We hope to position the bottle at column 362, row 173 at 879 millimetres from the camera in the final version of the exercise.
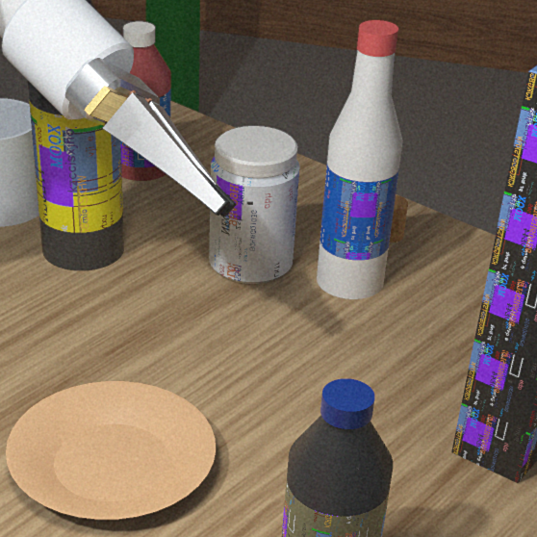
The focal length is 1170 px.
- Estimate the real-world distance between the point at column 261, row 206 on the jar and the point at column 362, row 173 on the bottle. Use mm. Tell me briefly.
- Roughly 91 millimetres in a straight line.
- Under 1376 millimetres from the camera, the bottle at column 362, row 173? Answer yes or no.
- Yes.
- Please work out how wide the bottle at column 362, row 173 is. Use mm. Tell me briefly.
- Close to 58 millimetres.
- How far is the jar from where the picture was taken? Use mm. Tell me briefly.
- Close to 988 millimetres.
